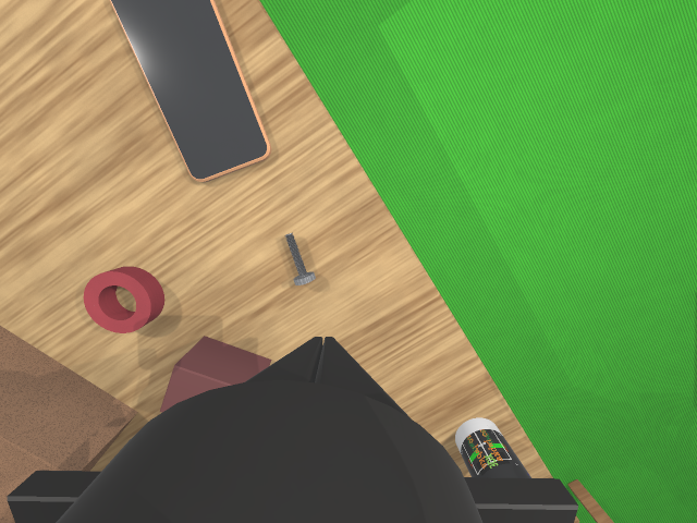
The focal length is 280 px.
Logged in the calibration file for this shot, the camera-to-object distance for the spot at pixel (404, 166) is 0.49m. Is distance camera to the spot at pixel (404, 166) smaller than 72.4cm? yes
